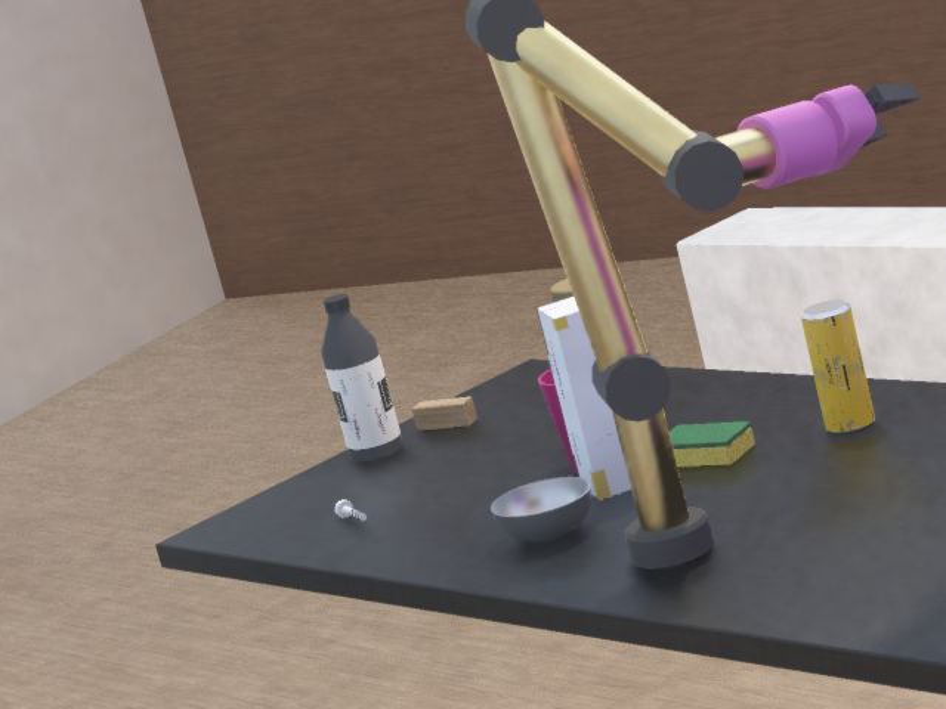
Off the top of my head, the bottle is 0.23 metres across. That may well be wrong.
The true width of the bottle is 0.06 metres.
